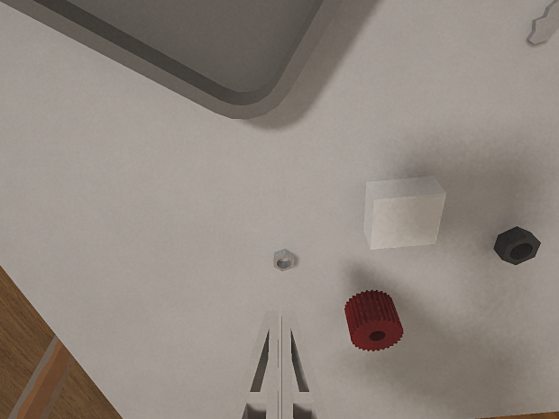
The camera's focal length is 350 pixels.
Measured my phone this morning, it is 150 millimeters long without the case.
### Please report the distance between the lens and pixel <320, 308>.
204 millimeters

